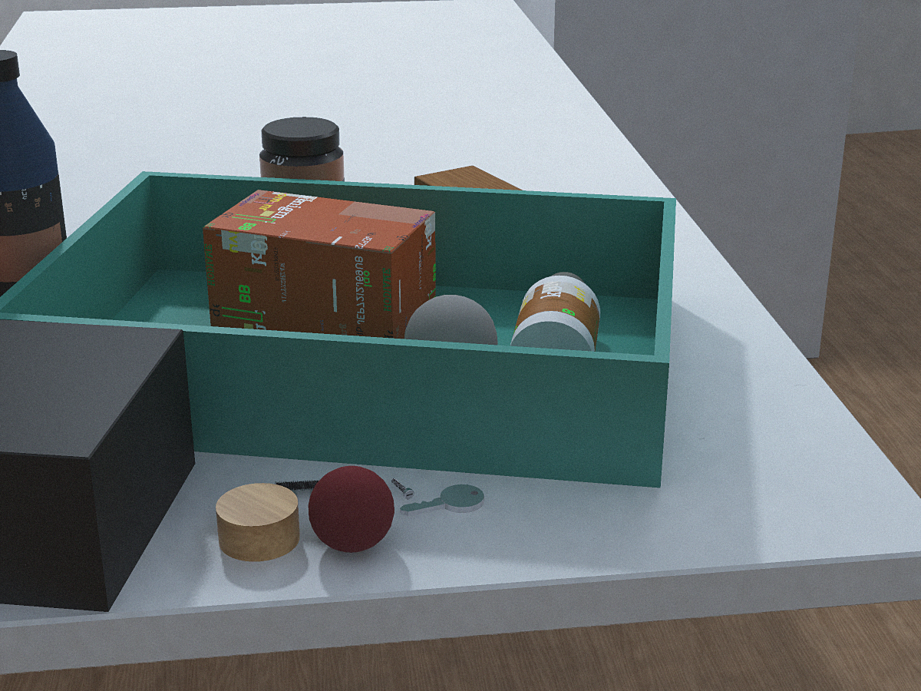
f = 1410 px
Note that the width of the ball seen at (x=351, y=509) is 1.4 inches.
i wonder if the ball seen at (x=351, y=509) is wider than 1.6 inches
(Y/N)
N
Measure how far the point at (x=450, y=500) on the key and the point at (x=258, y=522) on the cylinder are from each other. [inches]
3.6 inches
